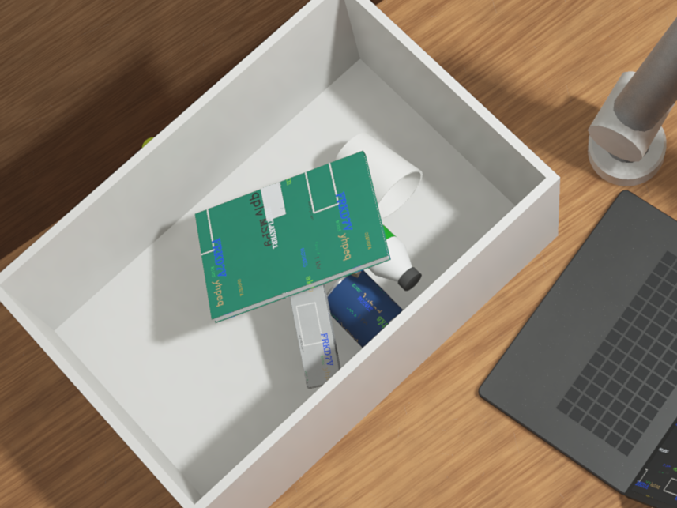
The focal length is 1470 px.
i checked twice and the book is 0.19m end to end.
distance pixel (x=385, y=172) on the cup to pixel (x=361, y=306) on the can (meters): 0.14
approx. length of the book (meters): 0.19
